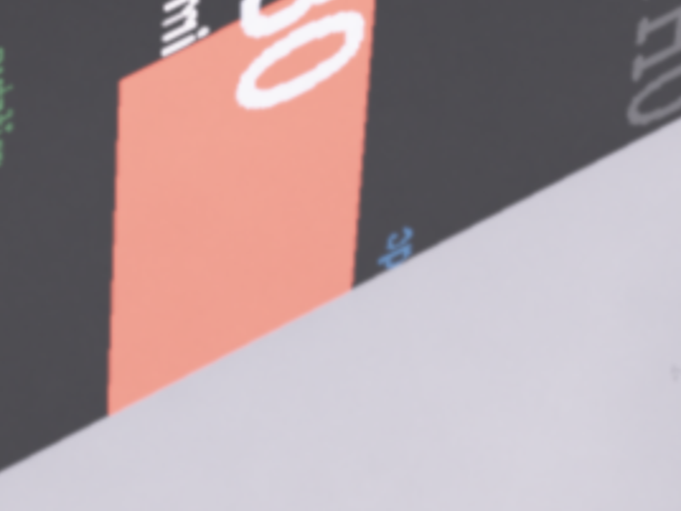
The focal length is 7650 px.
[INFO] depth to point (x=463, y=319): 77.4 cm
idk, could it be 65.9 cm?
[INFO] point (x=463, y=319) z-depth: 77.4 cm
